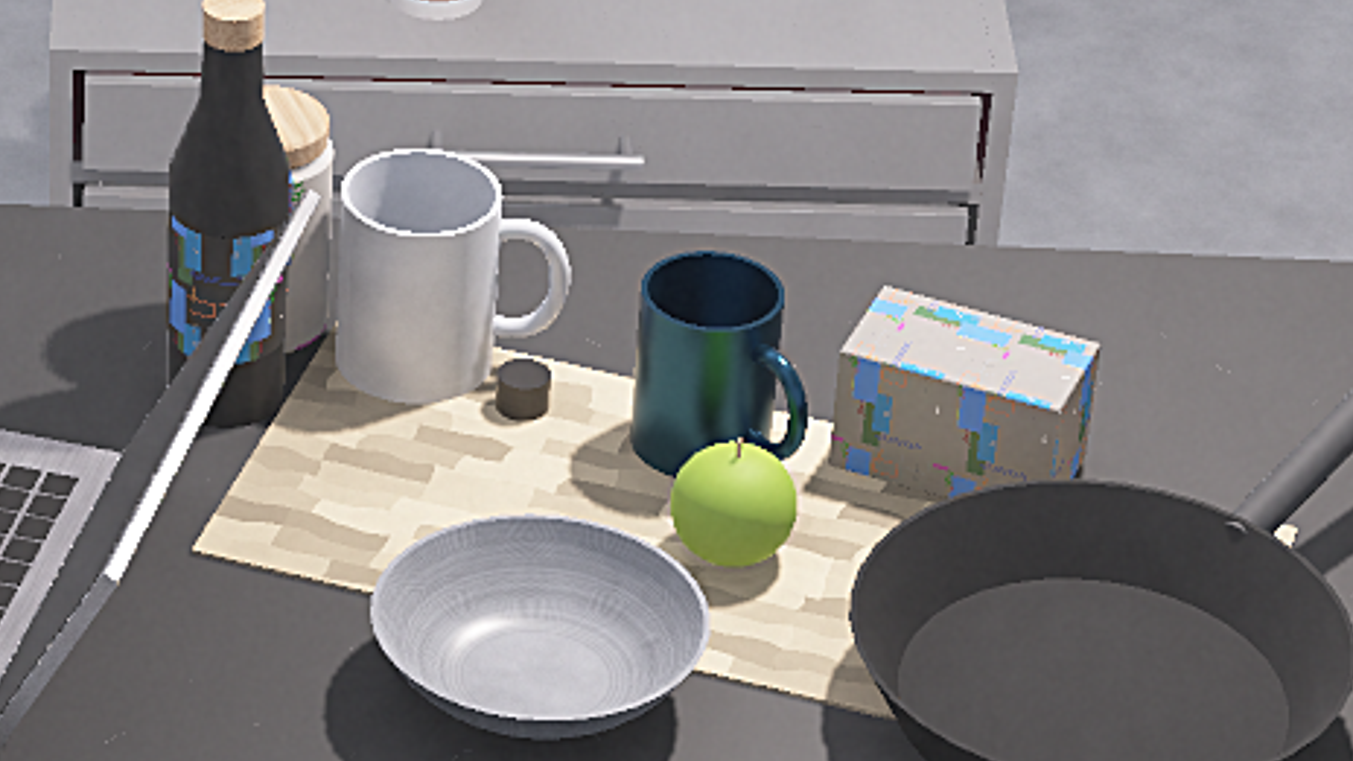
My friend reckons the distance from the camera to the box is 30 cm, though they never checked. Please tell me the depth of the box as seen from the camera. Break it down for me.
True size: about 12.7 cm
Edges: (838, 371), (1086, 438)
Size in the image = sqrt((1086 - 838)^2 + (438 - 371)^2) = 257 px
Focal length: about 5540 px
Distance from the camera = focal length * true size / size in the image = 5540 * 12.7 / 257 = 273.8 cm
